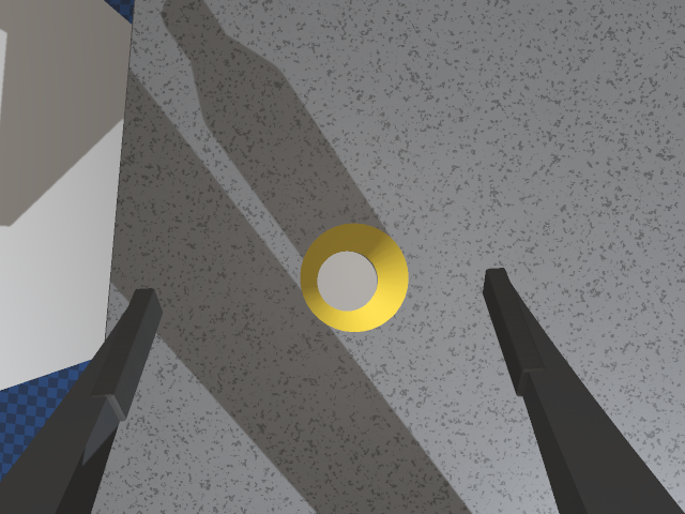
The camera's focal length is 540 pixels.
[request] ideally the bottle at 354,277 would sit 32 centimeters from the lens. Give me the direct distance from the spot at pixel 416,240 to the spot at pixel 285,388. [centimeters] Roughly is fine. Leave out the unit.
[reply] 15
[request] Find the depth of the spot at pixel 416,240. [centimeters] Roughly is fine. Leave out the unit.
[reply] 40
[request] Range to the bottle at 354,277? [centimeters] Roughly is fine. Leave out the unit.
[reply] 27
